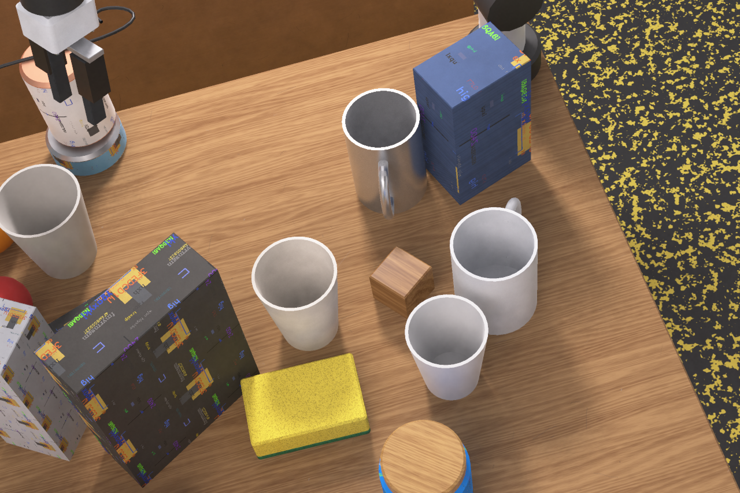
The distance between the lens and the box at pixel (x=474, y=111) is 121 centimeters.
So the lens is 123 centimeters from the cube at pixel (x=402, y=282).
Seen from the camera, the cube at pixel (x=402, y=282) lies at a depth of 123 centimeters.
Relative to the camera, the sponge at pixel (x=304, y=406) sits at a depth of 118 centimeters.
